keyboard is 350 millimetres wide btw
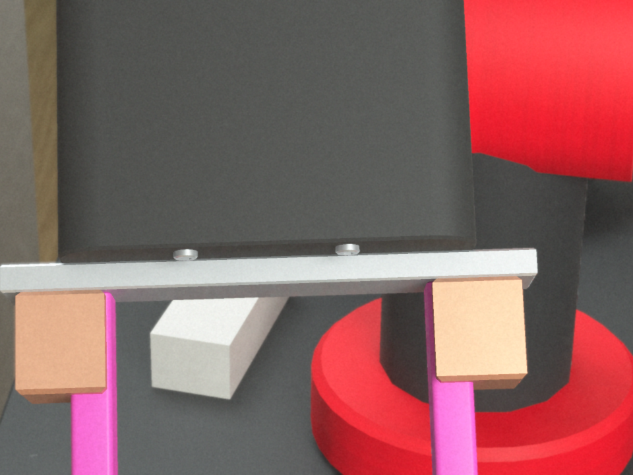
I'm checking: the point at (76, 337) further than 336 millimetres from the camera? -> yes
